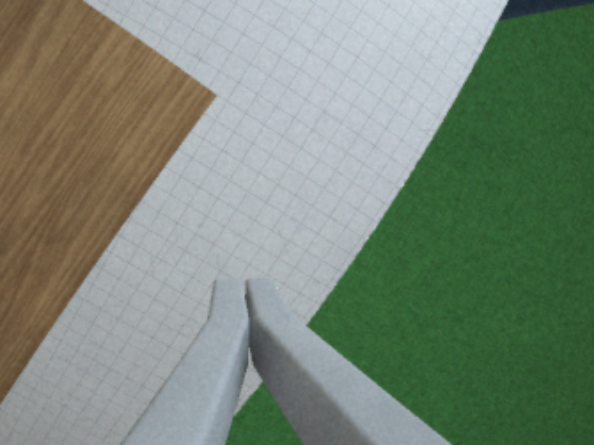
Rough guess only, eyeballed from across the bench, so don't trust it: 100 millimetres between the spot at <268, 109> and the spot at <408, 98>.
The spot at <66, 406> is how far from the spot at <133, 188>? 195 millimetres.
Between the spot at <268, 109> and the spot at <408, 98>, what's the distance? 98 millimetres.
